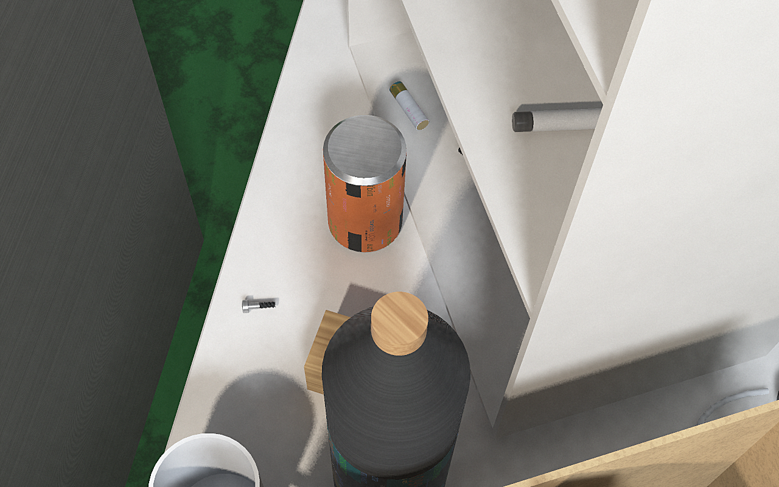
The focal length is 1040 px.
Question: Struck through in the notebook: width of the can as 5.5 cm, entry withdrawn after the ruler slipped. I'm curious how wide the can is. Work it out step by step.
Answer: Distance ~ 83.4 cm
Opposite edges: (325, 183), (404, 183)
Size in pixels = 404 - 325 = 79 px
True size = distance * size in pixels / focal length = 83.4 * 79 / 1040 = 6.3 cm
